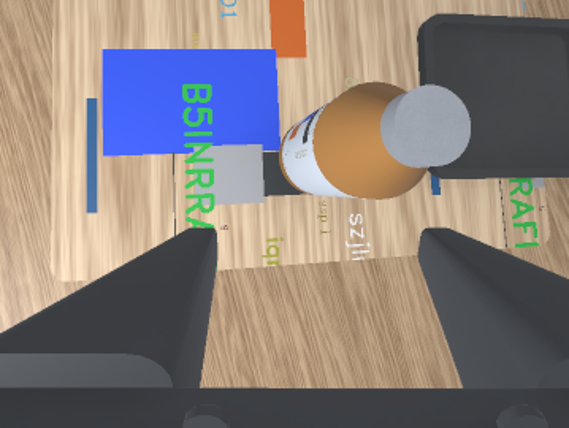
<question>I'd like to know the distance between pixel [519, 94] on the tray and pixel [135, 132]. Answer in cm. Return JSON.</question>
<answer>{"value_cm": 29.7}</answer>
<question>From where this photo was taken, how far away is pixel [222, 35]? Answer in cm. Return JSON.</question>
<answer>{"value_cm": 31.1}</answer>
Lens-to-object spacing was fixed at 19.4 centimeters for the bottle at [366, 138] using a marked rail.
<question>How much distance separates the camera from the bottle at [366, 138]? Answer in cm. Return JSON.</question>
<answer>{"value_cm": 19.4}</answer>
